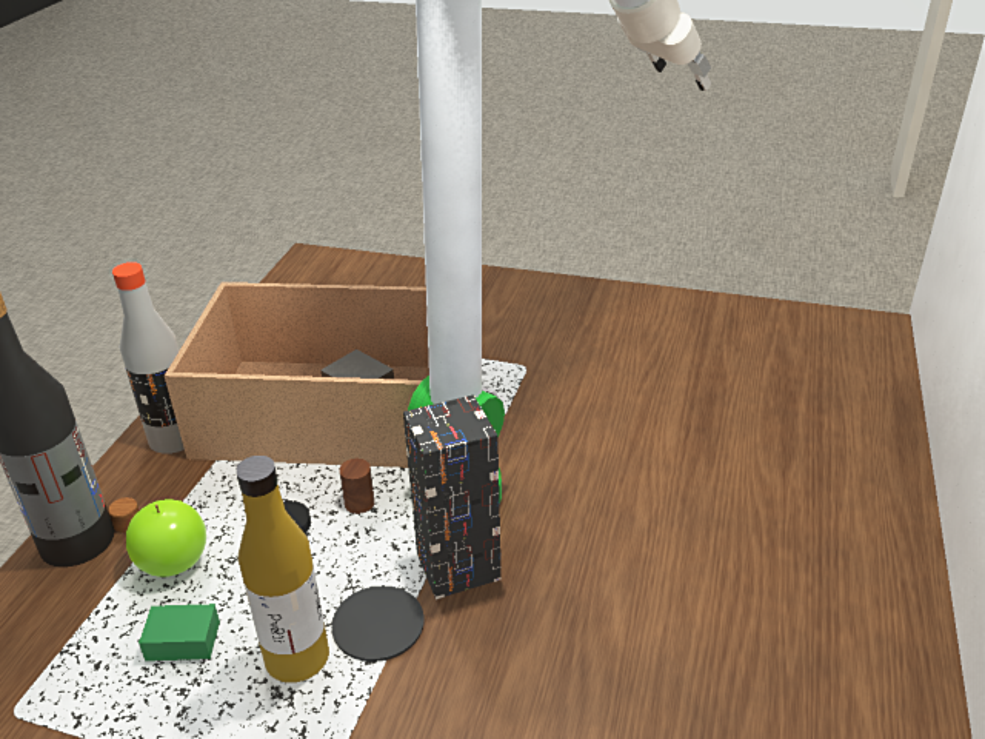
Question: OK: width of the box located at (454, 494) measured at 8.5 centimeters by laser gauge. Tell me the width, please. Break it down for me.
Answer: Actual span = 8.5 cm (your figure)
No estimate is needed, so the answer is 8.5 cm.
